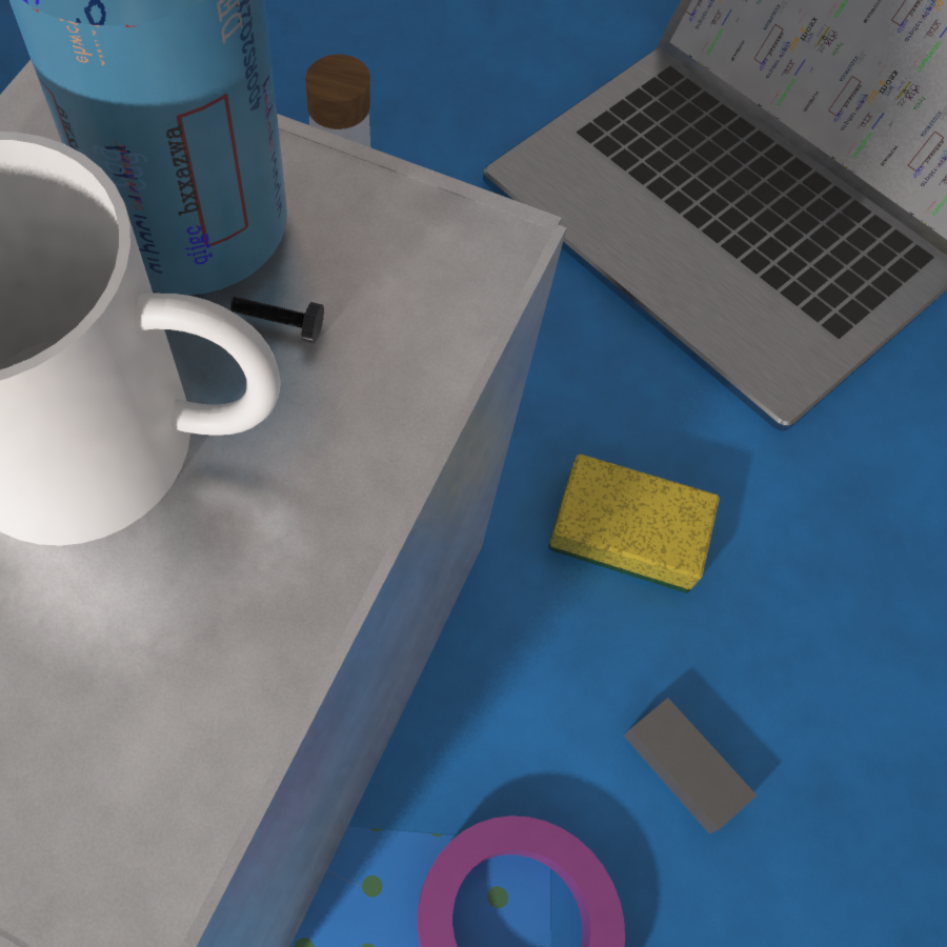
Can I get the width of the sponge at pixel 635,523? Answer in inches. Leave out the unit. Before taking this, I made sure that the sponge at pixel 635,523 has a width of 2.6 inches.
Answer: 2.6
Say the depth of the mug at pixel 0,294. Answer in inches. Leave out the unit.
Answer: 13.4
